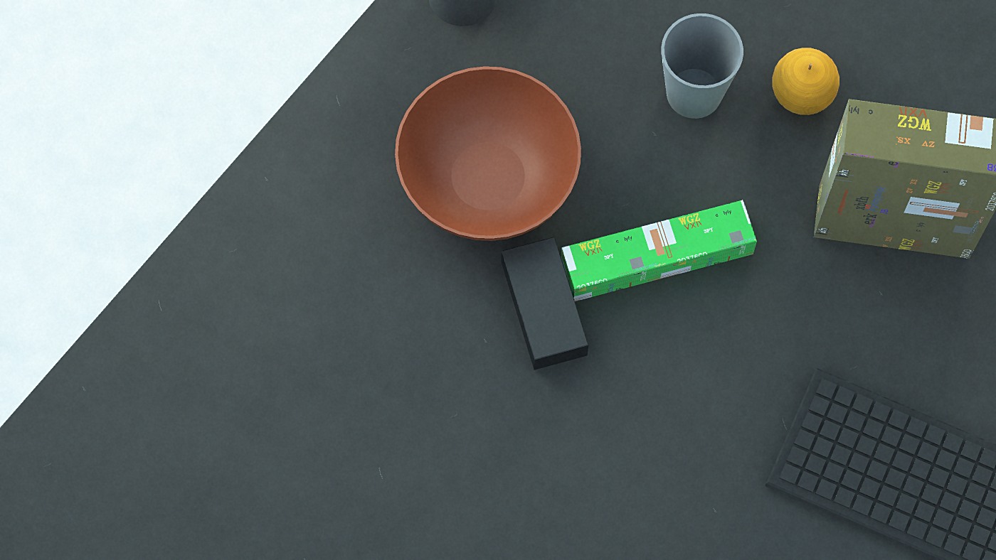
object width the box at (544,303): 0.06 meters
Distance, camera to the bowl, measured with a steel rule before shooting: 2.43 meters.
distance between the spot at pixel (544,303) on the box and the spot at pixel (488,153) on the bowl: 0.18 meters
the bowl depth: 2.43 meters
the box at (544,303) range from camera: 2.35 meters
